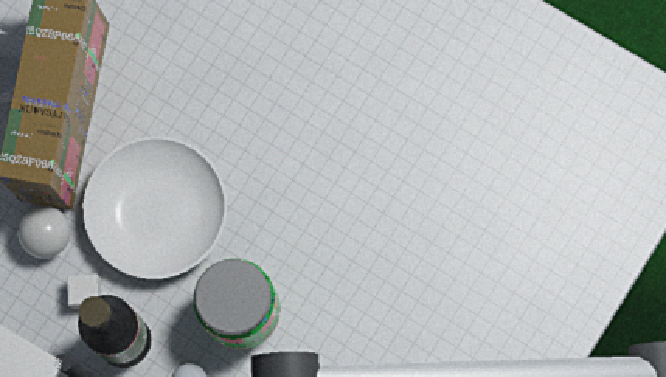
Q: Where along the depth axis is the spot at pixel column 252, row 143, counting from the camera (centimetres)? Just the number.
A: 286
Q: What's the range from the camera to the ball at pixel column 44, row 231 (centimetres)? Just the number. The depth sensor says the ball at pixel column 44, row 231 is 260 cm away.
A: 260
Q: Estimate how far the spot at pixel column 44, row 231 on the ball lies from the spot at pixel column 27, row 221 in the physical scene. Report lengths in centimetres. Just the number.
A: 2
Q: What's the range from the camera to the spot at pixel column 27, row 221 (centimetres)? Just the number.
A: 261
